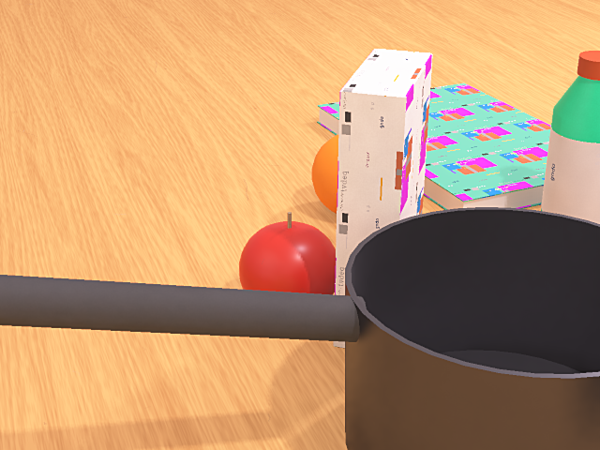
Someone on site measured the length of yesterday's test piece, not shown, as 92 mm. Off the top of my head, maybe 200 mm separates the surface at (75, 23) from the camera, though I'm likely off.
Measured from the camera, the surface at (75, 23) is 1307 mm away.
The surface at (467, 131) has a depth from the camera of 904 mm.
